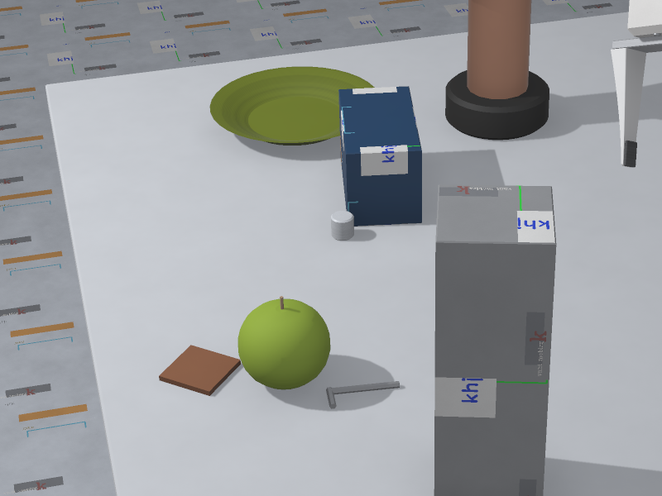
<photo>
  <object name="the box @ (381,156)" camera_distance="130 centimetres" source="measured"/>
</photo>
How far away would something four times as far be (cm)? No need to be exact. 520
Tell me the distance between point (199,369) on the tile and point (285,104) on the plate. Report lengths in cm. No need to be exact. 44
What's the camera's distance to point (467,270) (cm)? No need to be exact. 91
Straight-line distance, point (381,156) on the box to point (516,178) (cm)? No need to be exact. 16
